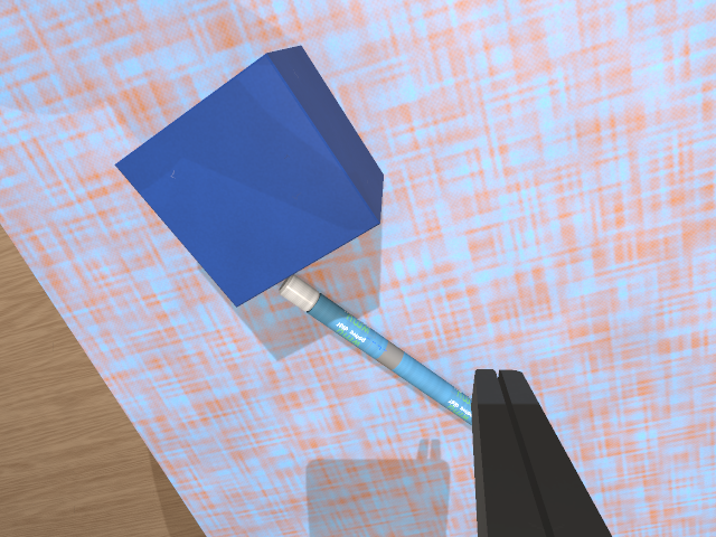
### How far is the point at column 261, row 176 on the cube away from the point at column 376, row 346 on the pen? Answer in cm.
9.8

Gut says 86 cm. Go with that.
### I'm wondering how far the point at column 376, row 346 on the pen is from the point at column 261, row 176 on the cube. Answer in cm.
9.8

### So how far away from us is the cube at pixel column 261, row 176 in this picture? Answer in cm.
13.6

